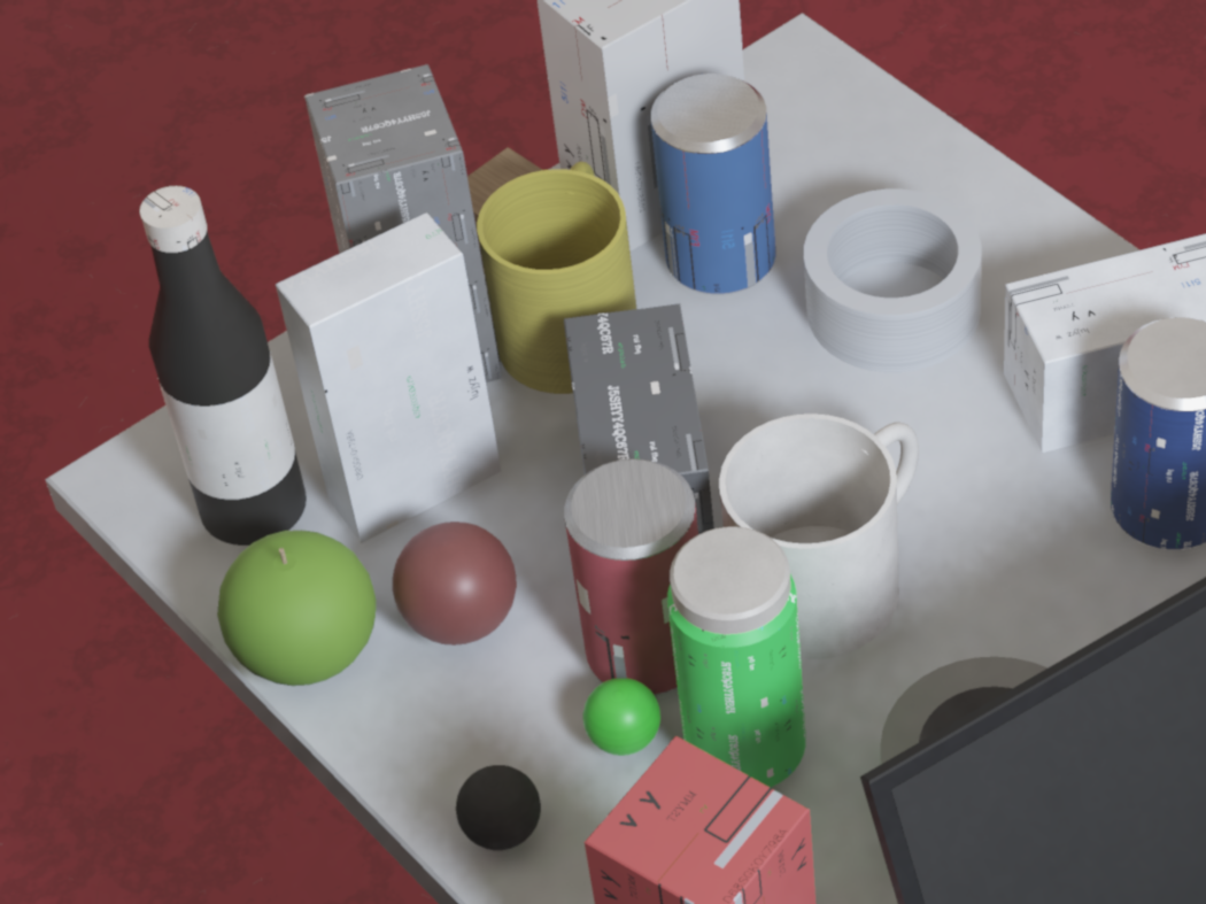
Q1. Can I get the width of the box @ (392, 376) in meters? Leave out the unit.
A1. 0.1

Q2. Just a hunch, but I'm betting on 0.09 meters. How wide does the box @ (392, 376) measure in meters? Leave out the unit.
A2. 0.1

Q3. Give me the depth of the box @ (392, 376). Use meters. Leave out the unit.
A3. 1.55

